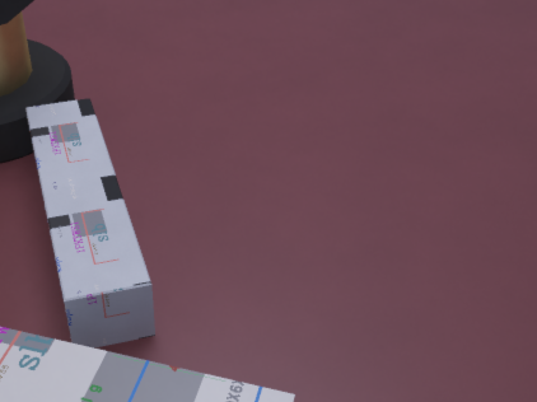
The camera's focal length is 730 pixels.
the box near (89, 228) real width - 4.2 centimeters
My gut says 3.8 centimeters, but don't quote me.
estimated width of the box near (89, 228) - 4.2 centimeters
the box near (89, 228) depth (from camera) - 38.2 centimeters
